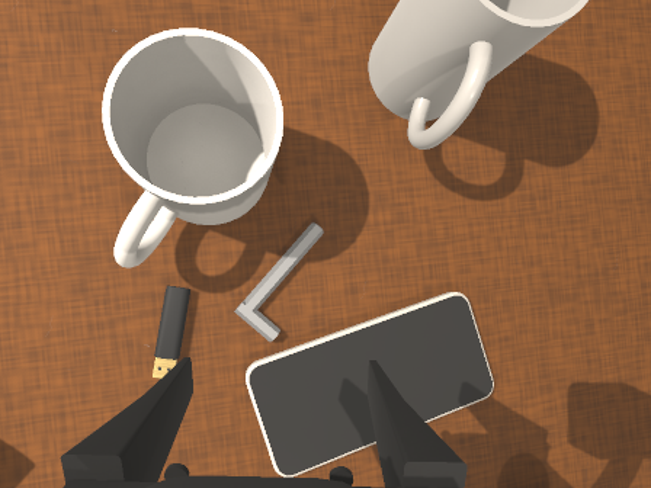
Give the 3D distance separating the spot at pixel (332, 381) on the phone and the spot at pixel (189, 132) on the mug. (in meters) 0.174 metres.
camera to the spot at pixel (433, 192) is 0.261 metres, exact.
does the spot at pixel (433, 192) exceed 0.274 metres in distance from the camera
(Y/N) N.
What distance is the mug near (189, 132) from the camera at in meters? 0.228 metres.
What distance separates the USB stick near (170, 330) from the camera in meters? 0.213 metres.
